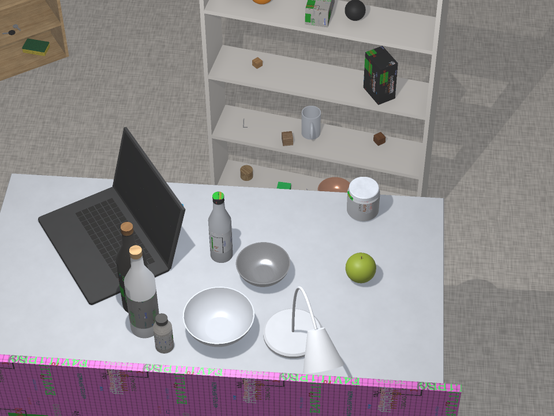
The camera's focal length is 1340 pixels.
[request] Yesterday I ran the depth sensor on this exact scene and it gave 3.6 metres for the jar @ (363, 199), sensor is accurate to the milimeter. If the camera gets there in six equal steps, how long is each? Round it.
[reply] 0.6 metres
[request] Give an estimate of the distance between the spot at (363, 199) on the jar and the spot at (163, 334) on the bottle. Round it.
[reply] ~0.7 metres
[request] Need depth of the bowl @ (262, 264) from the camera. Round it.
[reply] ~3.6 metres
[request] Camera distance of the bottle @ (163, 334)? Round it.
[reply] ~3.3 metres
